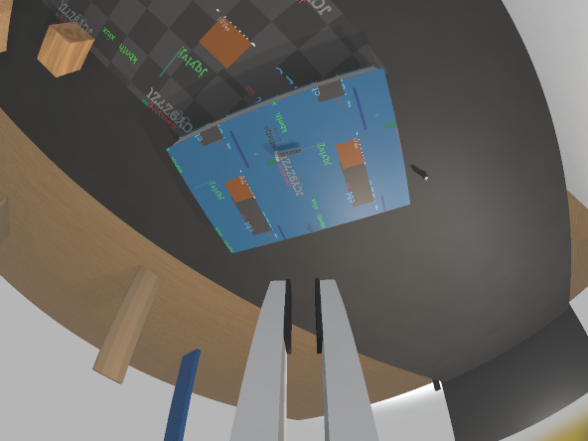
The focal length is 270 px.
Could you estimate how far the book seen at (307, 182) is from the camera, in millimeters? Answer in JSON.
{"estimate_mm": 256}

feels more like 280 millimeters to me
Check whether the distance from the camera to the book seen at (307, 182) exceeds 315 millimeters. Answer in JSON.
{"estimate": false}

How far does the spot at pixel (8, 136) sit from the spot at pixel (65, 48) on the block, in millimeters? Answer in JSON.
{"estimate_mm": 2051}

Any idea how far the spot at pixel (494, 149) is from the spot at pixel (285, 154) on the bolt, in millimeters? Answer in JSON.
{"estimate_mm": 248}

